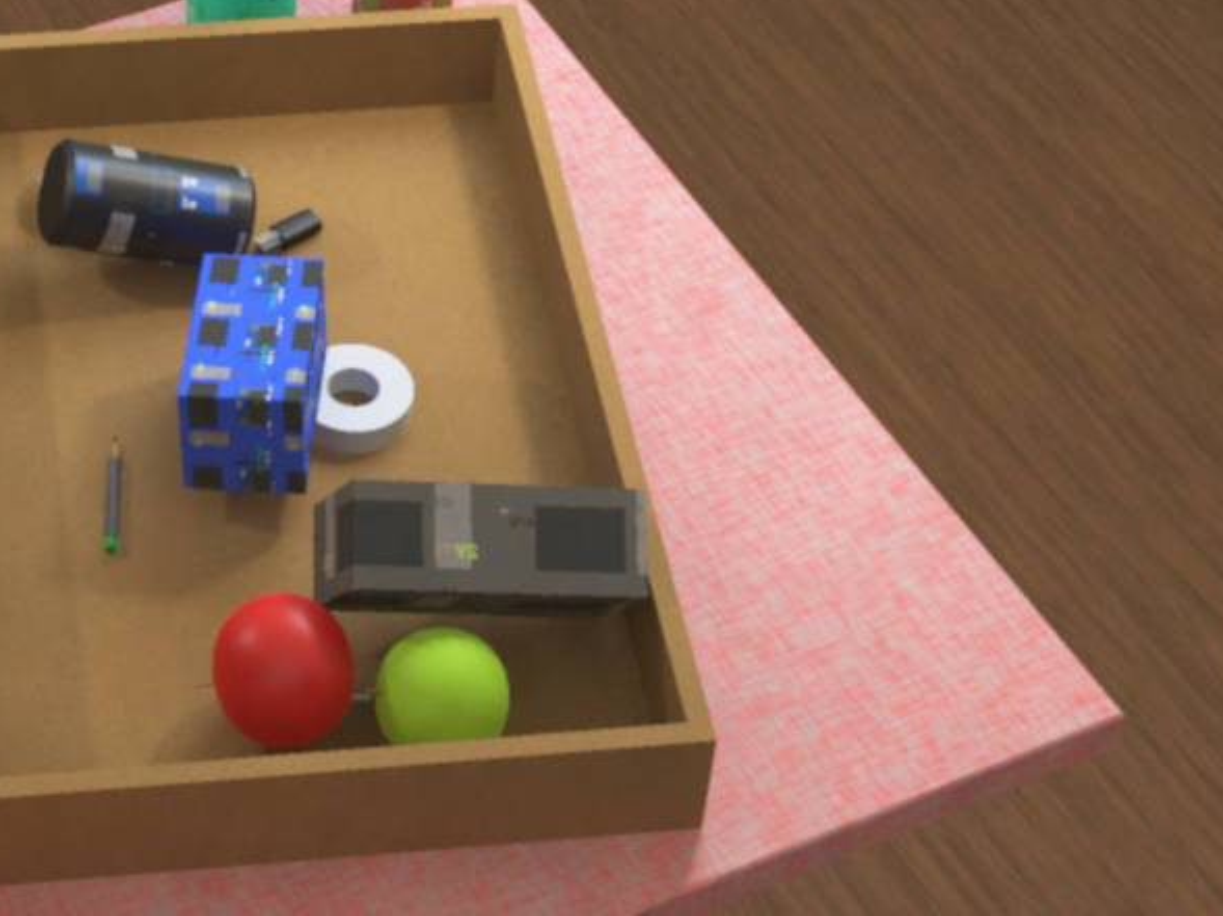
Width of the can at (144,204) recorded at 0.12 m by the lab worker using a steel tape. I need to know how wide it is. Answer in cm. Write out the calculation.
Physical size ~ 12.0 cm, as given
There's nothing to calculate: the width is 12.0 cm.
